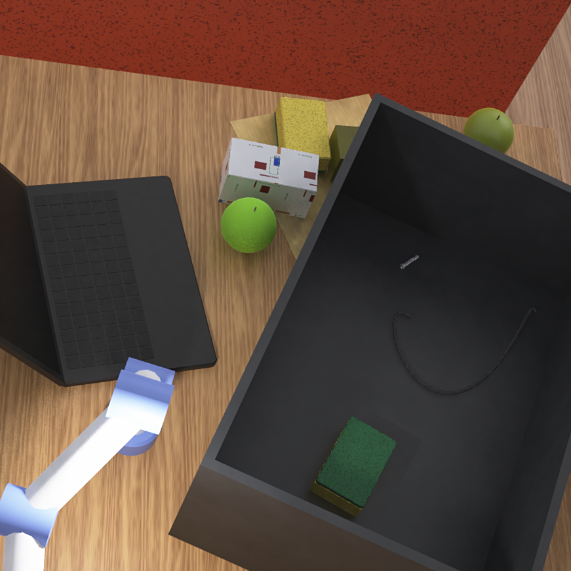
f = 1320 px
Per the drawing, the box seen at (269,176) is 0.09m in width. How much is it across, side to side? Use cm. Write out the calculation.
Actual span = 9.0 cm, as given
No estimate is needed, so the answer is 9.0 cm.
